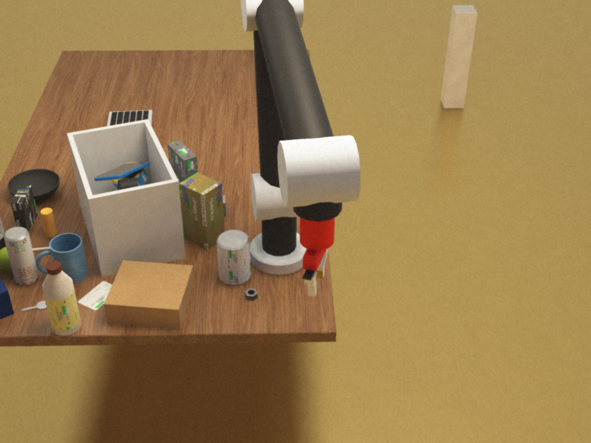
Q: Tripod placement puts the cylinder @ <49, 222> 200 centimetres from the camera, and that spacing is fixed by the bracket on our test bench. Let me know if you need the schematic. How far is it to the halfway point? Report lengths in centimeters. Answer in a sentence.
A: That comes to 100 centimetres.
